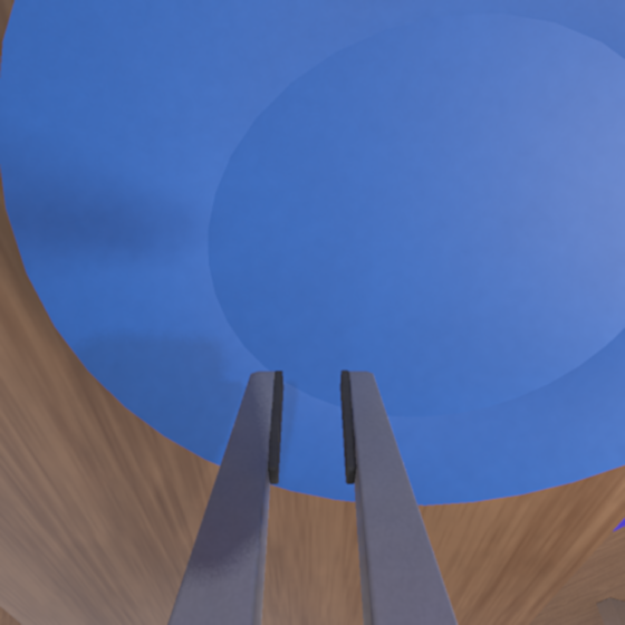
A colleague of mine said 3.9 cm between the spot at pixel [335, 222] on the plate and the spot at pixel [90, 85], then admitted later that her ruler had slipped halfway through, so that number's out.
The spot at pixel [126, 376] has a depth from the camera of 16.7 cm.
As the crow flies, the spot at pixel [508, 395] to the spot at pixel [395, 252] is 8.2 cm.
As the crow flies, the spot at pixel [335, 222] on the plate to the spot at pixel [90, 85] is 6.9 cm.
